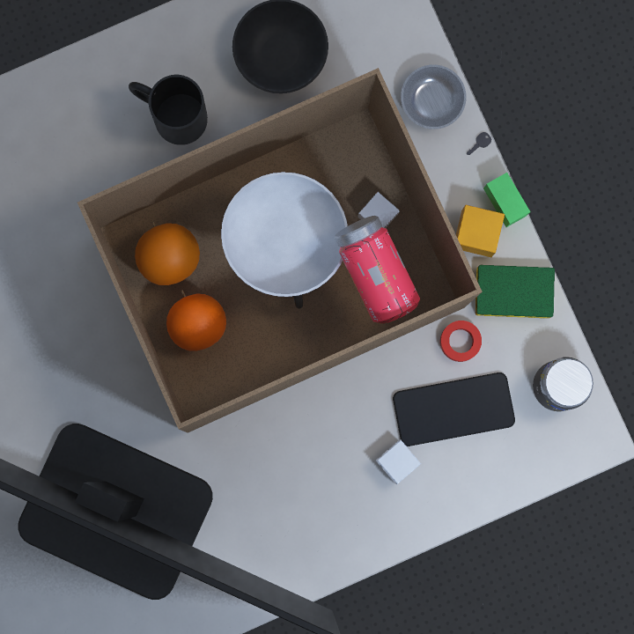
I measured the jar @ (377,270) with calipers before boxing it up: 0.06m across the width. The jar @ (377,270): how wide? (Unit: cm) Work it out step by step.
Physical size = 6.0 cm (from the question)
So the width is 6.0 cm.
